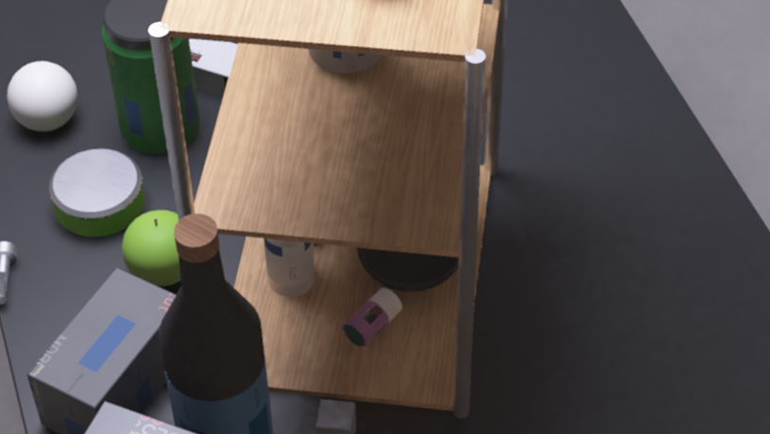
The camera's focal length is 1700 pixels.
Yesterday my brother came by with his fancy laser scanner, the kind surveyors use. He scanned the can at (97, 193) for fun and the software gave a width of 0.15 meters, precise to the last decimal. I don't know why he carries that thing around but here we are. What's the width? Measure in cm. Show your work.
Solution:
Physical span ~ 15.0 cm (your figure)
Answer: 15.0 cm
